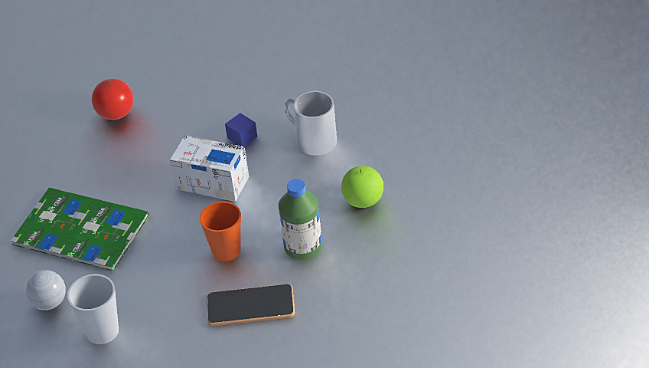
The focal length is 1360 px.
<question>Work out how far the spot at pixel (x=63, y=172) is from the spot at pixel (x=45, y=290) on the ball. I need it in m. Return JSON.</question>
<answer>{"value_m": 0.34}</answer>
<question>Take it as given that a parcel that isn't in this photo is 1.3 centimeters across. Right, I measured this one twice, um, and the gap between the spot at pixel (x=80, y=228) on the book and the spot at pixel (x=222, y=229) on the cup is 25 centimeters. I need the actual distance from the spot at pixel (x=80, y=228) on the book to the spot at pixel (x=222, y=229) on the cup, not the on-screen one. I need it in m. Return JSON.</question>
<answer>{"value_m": 0.25}</answer>
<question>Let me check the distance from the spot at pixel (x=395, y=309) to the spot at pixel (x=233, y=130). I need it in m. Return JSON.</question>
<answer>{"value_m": 0.49}</answer>
